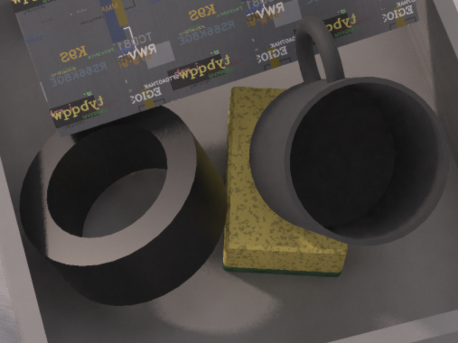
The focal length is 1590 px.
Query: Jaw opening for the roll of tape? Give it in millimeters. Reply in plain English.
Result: About 108 mm across.
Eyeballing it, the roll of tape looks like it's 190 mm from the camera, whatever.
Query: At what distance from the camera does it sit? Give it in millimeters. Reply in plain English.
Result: Its depth is about 873 mm.
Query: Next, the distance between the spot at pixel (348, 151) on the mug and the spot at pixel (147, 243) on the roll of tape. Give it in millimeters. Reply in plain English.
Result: Approximately 138 mm.
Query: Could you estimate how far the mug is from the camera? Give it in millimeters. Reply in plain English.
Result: About 928 mm from the camera.
